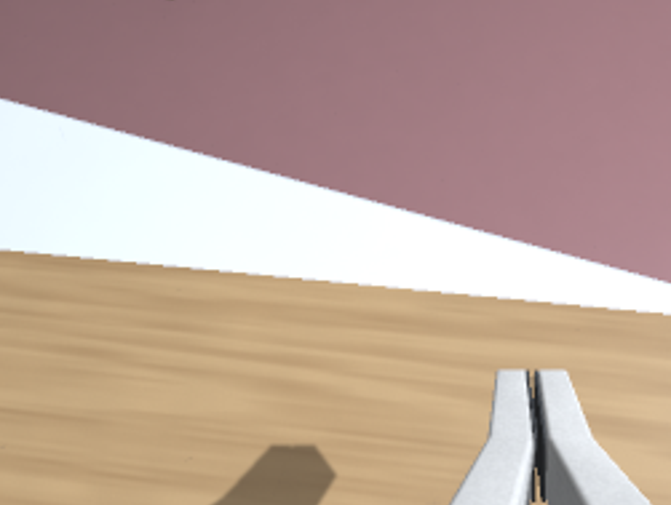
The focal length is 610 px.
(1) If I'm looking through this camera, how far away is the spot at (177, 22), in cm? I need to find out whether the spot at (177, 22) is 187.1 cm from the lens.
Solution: Approximately 162.3 cm.
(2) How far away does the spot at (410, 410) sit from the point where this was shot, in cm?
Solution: Approximately 21.8 cm.
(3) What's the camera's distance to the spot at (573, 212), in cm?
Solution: Approximately 116.3 cm.
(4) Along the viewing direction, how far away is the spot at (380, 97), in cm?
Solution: Approximately 138.8 cm.
